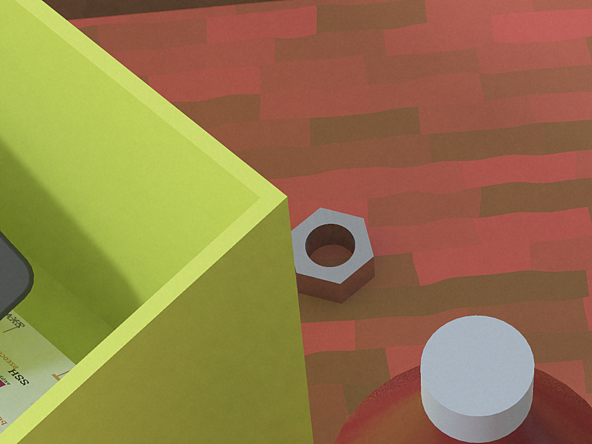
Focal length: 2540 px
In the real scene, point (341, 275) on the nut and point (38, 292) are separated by 0.126 m, point to point.
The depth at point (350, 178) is 1.069 m.
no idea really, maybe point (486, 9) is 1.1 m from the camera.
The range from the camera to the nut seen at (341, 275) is 1.026 m.
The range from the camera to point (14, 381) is 0.944 m.
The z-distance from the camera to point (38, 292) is 1.045 m.
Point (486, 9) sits 1.11 m from the camera.
